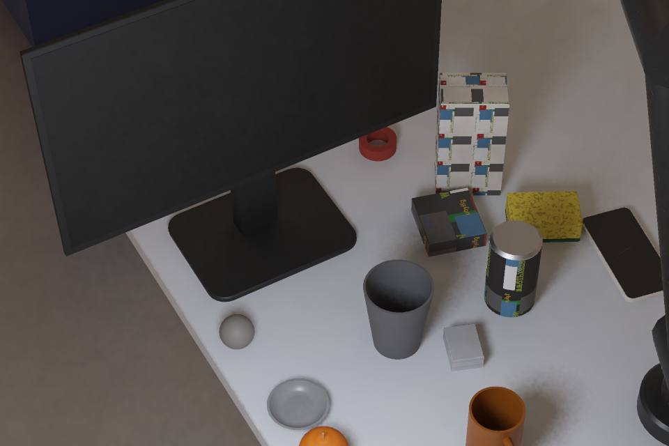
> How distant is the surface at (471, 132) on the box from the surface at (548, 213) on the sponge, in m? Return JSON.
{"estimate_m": 0.15}
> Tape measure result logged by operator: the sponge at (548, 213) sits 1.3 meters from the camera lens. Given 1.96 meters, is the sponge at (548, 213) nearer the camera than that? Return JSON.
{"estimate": true}
